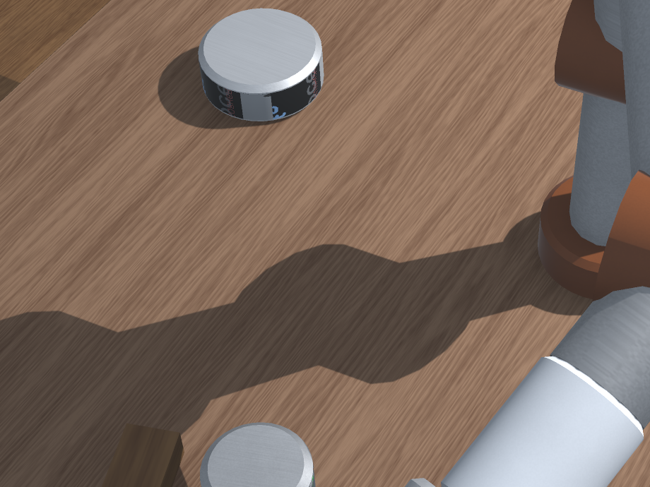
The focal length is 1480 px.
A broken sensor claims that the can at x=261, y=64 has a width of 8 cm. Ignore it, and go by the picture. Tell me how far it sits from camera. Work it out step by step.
Real size ≈ 8.3 cm
Edge pixels: (200, 70), (322, 59)
Size in pixels = √((322 - 200)² + (70 - 59)²) = 122 px
Distance from the camera = focal length · real size / size in pixels = 1480 · 8.3 / 122 = 100.7 cm
